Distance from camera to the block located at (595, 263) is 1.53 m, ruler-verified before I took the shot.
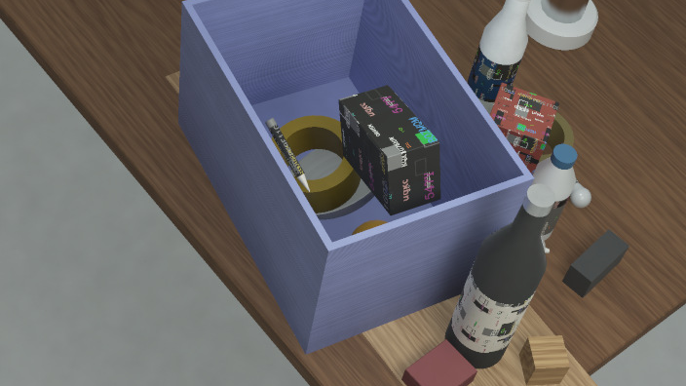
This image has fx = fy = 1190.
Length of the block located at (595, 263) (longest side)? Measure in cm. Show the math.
Depth = 153.0 cm, as given
Edges: (570, 287), (620, 238)
Span in pixels = sqrt((620 - 570)**2 + (287 - 238)**2) = 70 px
Physical span = depth * span in pixels / focal length = 153.0 * 70 / 1190 = 9.0 cm
